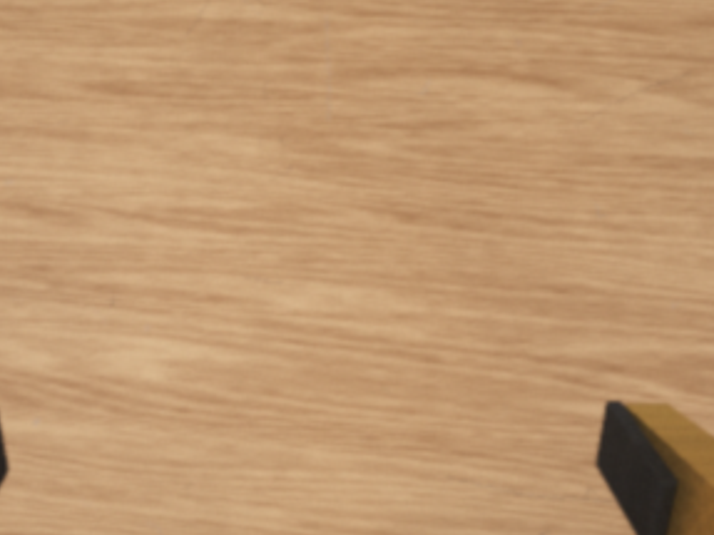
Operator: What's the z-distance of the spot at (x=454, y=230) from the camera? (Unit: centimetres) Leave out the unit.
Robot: 31.7
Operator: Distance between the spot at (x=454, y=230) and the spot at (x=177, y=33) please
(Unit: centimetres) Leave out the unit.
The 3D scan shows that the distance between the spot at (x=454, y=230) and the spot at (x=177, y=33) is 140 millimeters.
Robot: 14
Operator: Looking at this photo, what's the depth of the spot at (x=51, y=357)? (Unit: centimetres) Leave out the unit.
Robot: 29.6
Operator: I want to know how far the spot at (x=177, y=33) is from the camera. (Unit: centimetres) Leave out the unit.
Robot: 33.2
